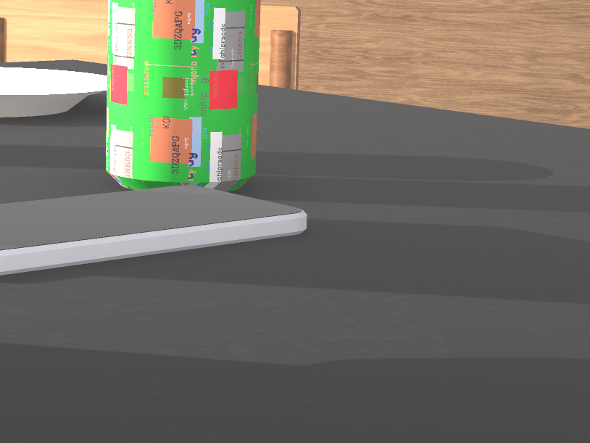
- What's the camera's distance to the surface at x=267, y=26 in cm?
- 207 centimetres
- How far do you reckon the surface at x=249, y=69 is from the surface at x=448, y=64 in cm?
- 230.7 centimetres
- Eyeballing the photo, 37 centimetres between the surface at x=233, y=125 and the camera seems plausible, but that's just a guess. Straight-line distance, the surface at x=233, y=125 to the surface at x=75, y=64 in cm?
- 60.6 centimetres
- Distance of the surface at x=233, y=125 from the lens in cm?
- 68.8 centimetres
